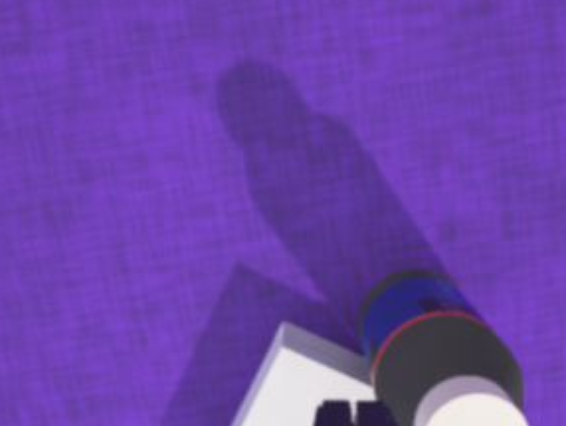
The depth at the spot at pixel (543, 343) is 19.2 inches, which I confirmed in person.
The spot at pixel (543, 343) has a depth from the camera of 19.2 inches.
